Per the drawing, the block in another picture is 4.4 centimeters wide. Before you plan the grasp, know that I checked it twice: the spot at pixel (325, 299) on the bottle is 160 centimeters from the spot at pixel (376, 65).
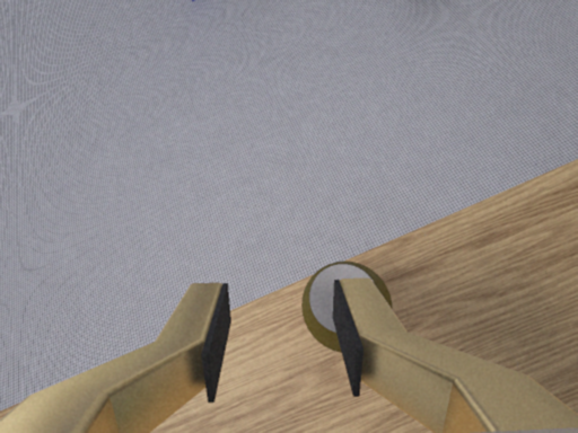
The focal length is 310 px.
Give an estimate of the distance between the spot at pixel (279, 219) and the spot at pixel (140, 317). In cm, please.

68.8

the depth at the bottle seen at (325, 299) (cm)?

14.3

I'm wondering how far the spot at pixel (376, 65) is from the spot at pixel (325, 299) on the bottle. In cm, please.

160

